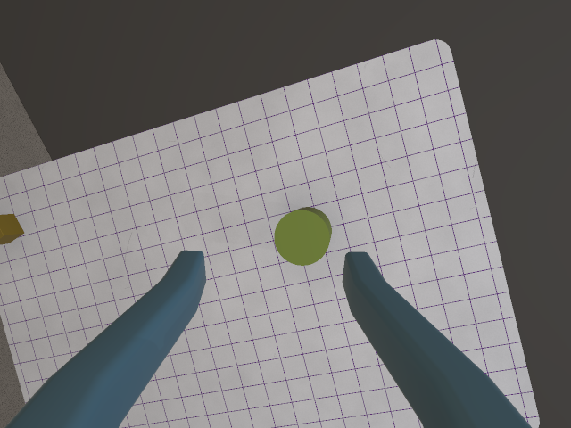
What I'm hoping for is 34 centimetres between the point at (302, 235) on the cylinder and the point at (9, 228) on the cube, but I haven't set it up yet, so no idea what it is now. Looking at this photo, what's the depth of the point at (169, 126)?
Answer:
27.6 centimetres
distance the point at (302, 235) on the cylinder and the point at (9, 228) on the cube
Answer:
25.4 centimetres
